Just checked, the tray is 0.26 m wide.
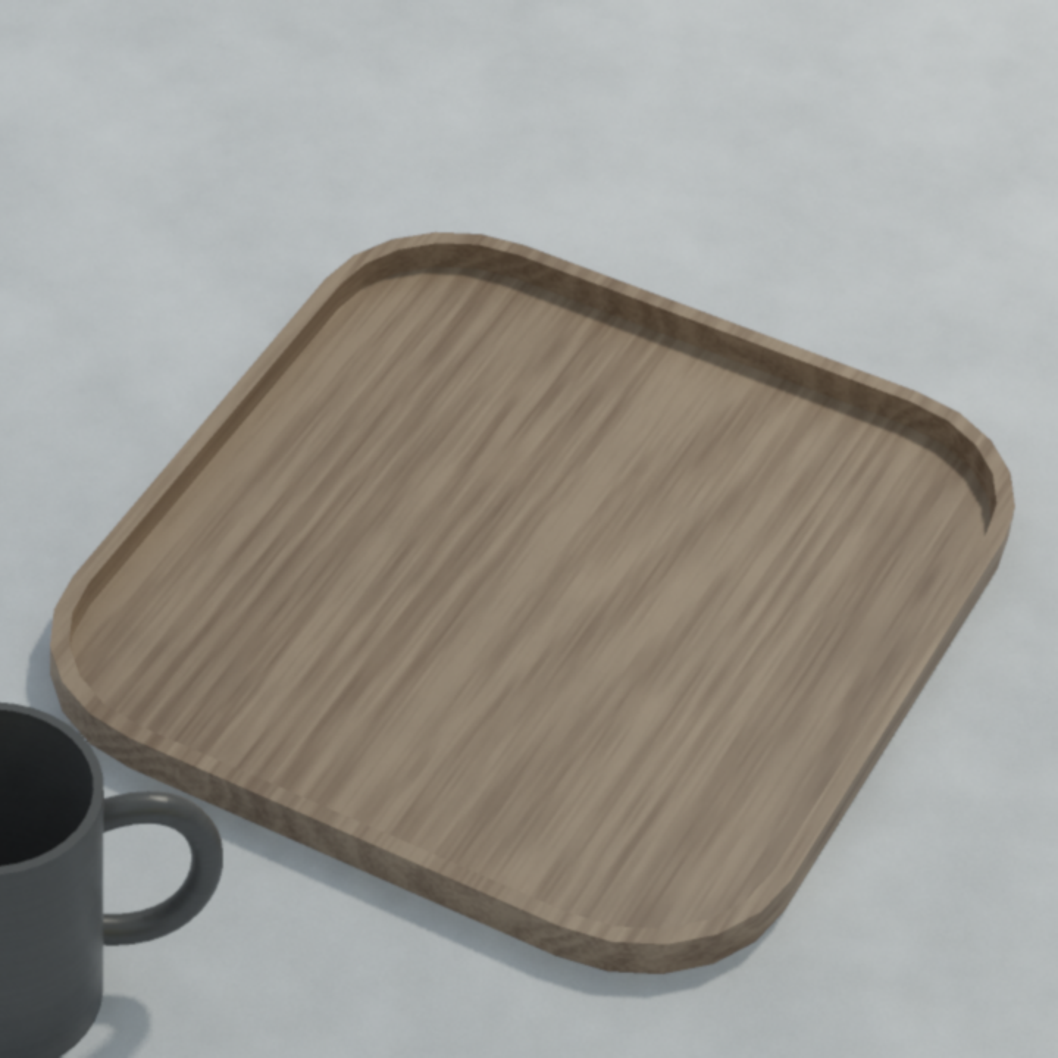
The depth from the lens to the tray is 1.38 m.
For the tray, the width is 0.26 m.
